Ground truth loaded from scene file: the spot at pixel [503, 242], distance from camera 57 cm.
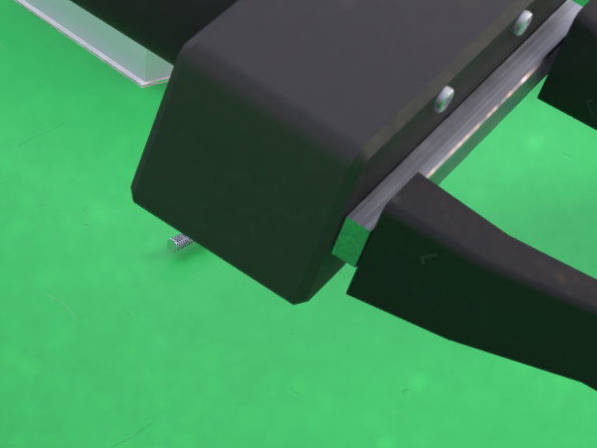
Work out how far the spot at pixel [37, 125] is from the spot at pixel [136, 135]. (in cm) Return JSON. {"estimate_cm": 3.4}
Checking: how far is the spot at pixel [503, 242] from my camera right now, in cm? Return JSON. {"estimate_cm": 57}
